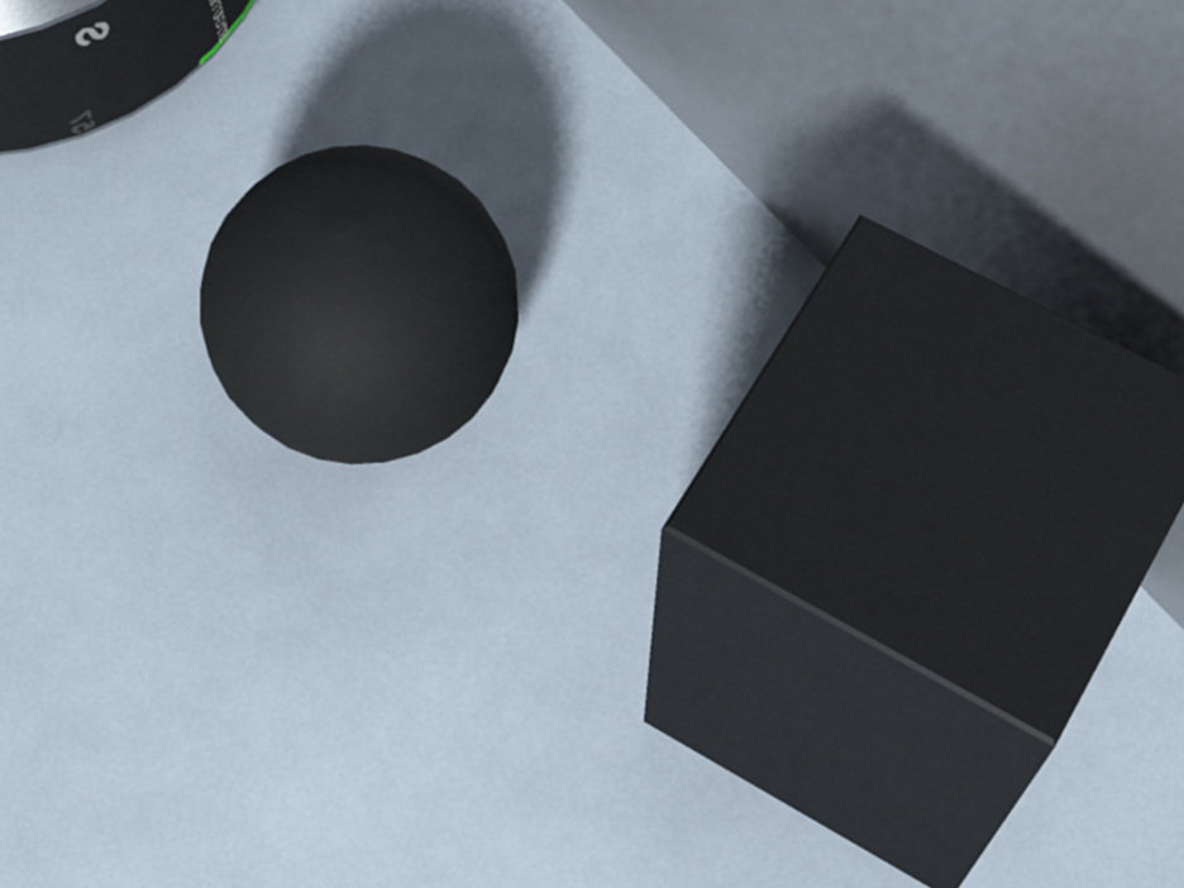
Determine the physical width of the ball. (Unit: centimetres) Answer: 3.8 cm
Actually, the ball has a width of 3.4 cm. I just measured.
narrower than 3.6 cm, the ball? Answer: yep
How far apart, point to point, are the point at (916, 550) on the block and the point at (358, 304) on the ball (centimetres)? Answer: 6.8 cm
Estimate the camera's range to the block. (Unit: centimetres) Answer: 19 cm
